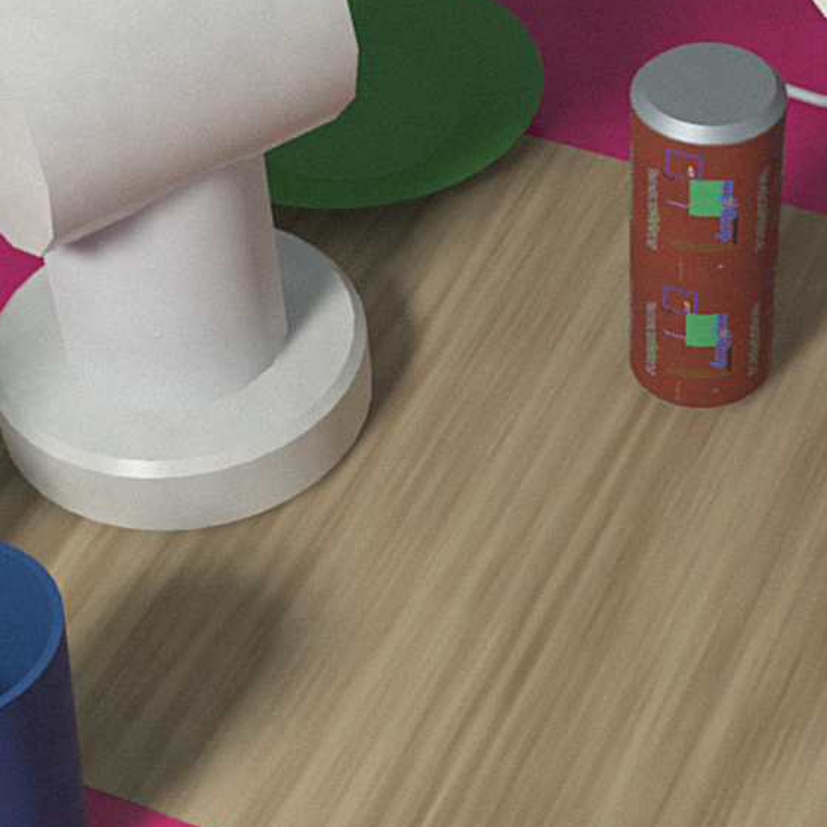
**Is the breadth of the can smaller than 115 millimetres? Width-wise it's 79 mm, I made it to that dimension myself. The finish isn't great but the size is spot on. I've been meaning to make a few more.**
Yes.

